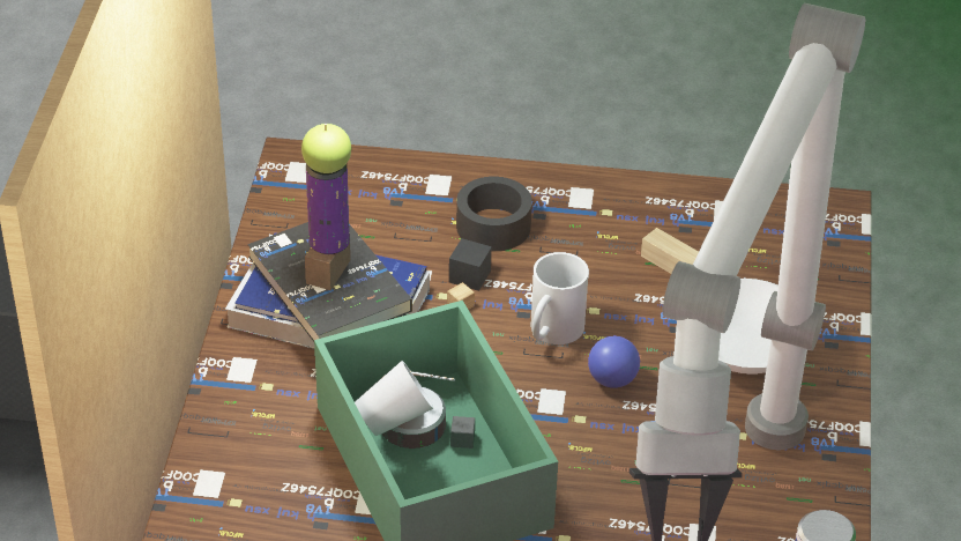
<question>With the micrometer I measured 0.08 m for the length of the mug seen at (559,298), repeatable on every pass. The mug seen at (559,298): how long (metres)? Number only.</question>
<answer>0.08</answer>
